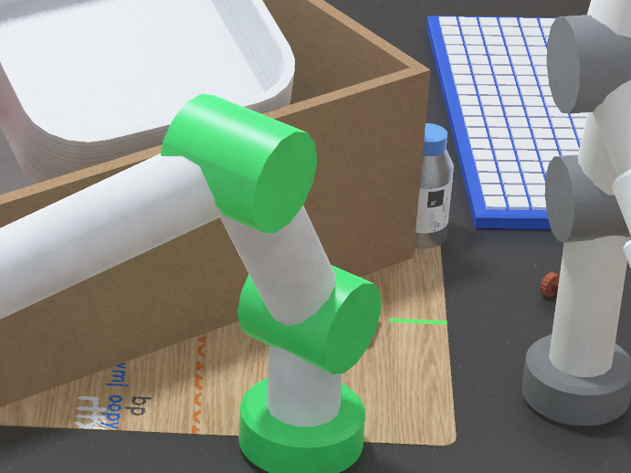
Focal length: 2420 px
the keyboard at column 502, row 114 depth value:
2.1 m
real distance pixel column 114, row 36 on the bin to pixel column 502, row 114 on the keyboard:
0.4 m
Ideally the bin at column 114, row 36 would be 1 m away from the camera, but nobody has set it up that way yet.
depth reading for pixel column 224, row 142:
1.5 m
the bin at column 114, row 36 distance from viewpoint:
1.9 m
